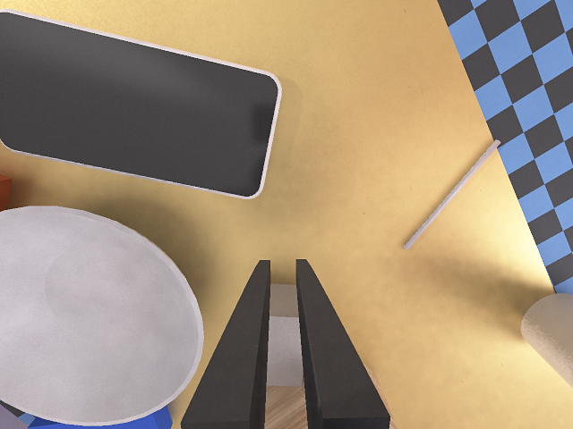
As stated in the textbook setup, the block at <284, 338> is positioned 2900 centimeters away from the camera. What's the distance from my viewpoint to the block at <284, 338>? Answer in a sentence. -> That 2900 centimeters doesn't fit this picture. I'd estimate 16.1 centimeters.
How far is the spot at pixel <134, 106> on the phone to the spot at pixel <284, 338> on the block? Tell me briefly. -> About 14.7 centimeters, straight-line.
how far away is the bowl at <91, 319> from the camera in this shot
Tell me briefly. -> 18.8 centimeters or so.
